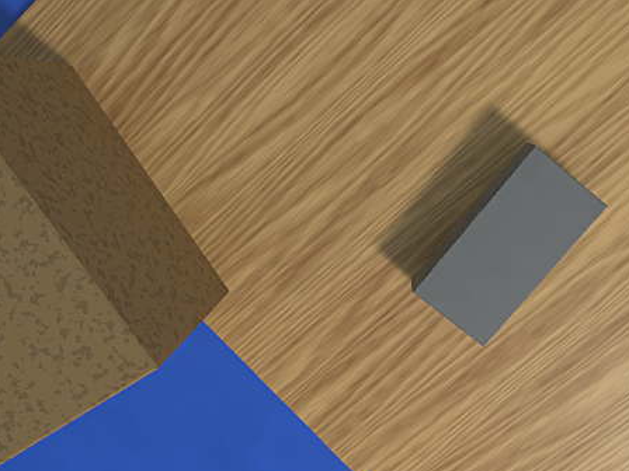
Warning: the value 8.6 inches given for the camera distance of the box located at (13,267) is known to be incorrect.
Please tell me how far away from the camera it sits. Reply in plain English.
Maybe 7.3 inches.
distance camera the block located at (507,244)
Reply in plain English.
9.1 inches or so.
